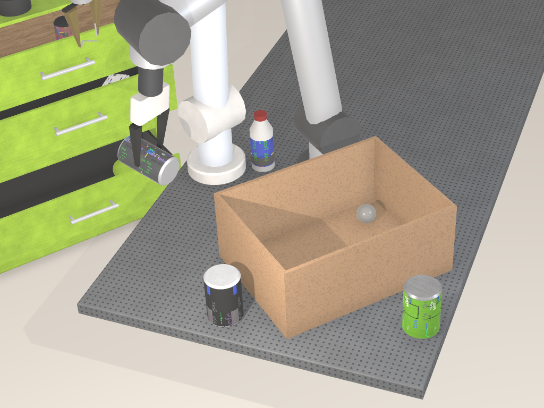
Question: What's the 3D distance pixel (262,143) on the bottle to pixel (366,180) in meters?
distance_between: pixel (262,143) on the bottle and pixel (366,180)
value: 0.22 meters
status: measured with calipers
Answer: 0.22 meters

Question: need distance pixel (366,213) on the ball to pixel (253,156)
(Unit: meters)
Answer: 0.28 meters

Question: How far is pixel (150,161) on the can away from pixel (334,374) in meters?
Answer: 0.47 meters

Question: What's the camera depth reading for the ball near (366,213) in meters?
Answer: 1.95 meters

